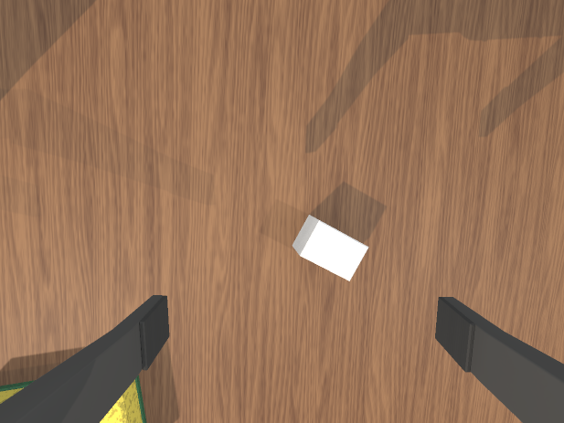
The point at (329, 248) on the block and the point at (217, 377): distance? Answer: 0.132 m
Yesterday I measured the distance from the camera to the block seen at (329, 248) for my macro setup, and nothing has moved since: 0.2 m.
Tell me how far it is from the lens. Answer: 0.2 m
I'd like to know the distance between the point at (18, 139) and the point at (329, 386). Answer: 0.285 m
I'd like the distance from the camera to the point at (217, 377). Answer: 0.233 m
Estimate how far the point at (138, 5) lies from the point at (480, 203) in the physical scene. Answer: 0.286 m
